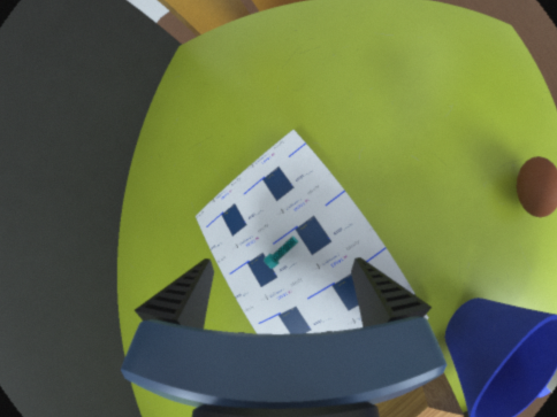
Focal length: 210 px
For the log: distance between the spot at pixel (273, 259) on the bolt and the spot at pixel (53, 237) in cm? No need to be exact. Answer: 39 centimetres.
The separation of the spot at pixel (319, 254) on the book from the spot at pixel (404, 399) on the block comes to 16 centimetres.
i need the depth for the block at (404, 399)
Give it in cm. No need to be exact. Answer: 10 centimetres.
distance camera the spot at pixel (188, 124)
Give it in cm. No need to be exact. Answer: 28 centimetres.
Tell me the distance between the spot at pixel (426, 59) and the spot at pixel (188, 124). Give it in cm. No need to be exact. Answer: 35 centimetres.
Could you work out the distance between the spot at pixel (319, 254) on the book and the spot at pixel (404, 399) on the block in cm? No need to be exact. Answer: 16 centimetres.
